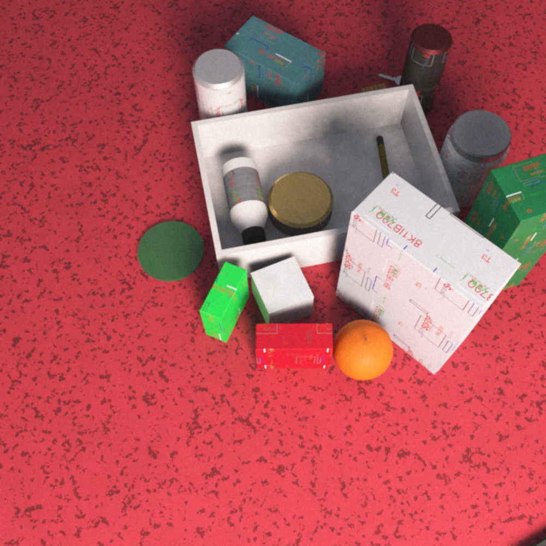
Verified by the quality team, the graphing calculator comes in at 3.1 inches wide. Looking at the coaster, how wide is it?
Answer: 3.4 inches
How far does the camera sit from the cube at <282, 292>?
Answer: 31.2 inches
